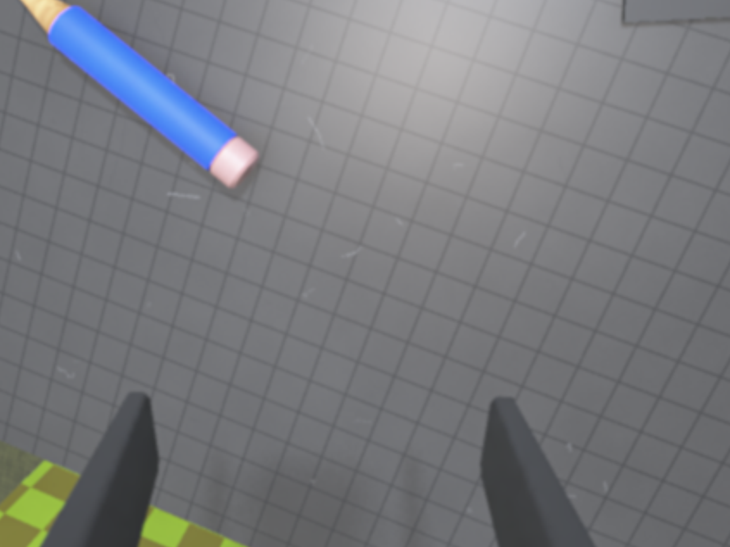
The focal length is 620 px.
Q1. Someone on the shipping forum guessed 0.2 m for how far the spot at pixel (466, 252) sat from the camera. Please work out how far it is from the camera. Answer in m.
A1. 0.19 m.

